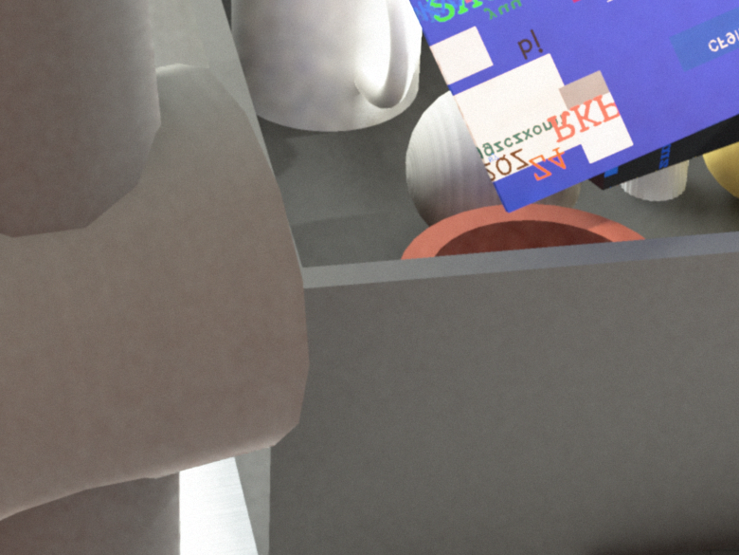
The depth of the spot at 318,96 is 108cm.
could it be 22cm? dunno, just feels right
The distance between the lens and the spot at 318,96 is 108cm.
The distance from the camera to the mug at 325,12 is 106cm.
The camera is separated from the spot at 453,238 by 94cm.
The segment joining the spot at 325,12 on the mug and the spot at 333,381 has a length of 28cm.
